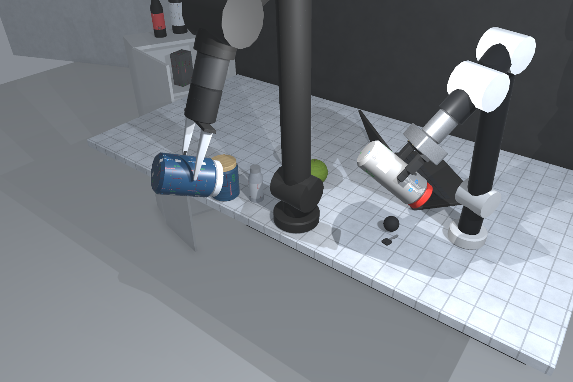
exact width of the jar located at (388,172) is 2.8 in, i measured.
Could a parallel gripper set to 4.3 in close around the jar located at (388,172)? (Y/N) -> Y
